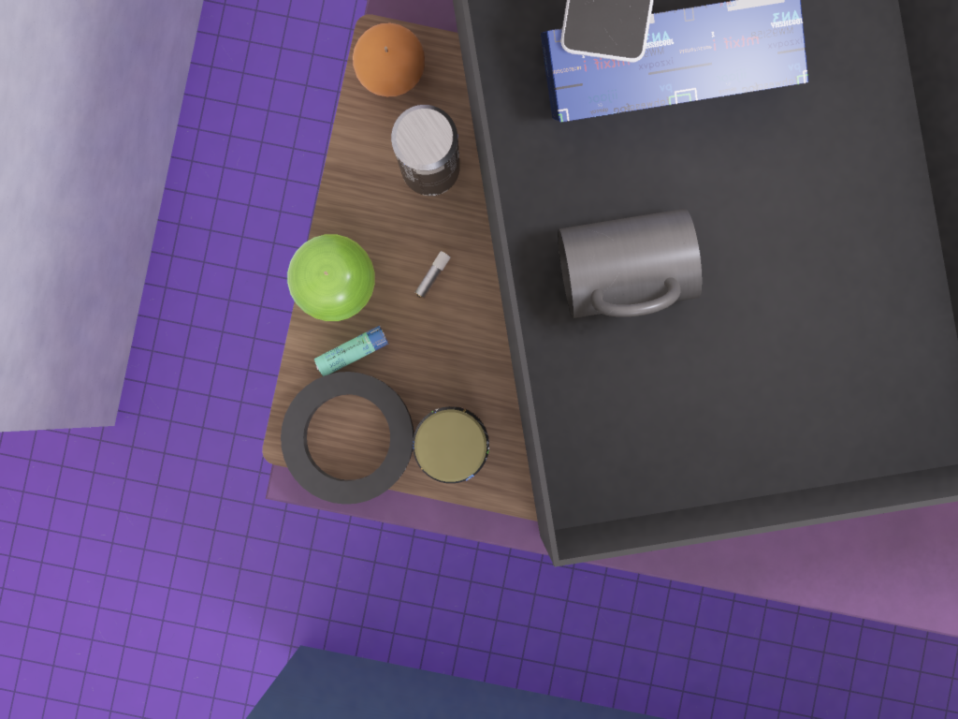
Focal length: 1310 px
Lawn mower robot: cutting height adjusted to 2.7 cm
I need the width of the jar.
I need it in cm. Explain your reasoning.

Depth: about 105.3 cm
Edge pixels: (413, 445), (488, 445)
Apparent span = 488 - 413 = 75 px
Physical span = depth * apparent span / focal length = 105.3 * 75 / 1310 = 6.0 cm
